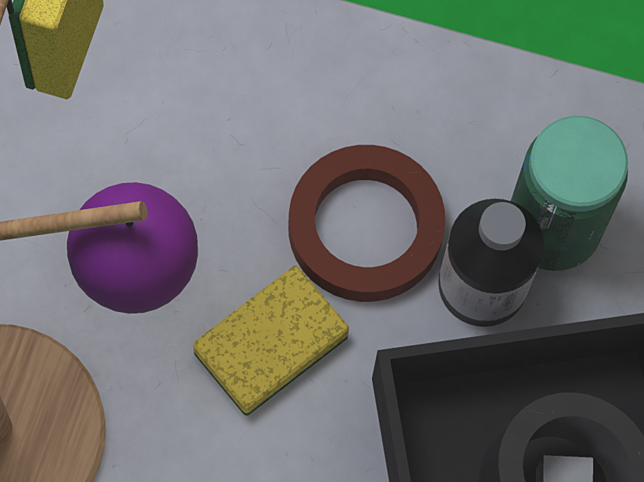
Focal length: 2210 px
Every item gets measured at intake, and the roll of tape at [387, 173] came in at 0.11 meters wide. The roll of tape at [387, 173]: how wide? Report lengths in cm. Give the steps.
Physical size = 11.0 cm (given)
No estimate is needed, so the answer is 11.0 cm.
